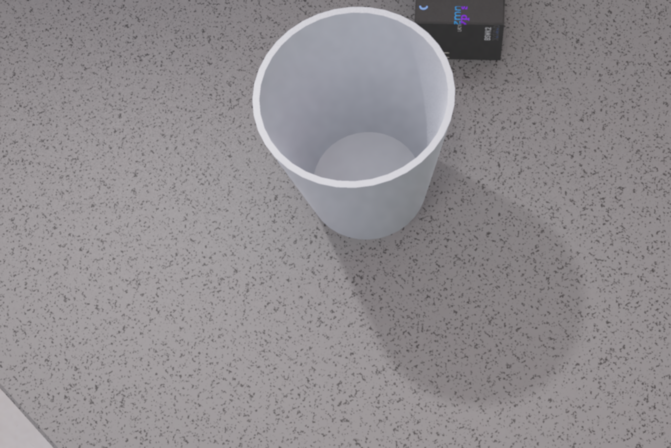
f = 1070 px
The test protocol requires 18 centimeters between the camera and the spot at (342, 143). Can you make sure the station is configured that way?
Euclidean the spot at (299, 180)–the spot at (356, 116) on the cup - 9.8 centimeters
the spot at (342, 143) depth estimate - 58.2 centimeters
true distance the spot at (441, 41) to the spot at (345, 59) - 7.7 centimeters
